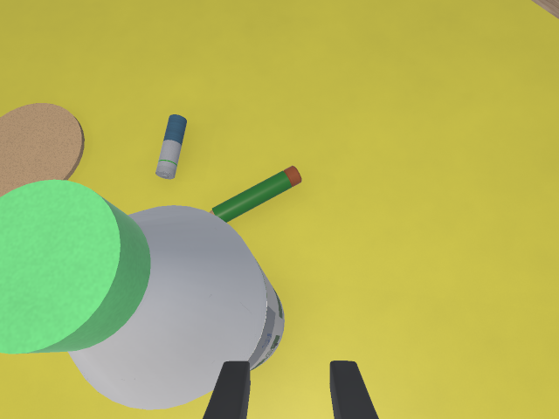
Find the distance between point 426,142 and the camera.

It's roughly 28 cm from the lens.

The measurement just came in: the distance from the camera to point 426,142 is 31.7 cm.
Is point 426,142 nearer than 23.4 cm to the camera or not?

No.

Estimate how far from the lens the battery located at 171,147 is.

The camera is 31.5 cm from the battery located at 171,147.

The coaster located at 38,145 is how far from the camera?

That's 33.8 cm.

